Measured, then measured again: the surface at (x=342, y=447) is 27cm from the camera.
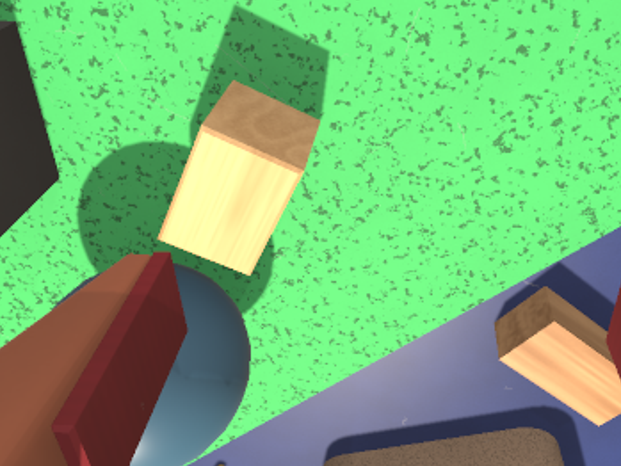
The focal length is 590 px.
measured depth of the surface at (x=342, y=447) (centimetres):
27
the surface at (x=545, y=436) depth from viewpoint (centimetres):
24
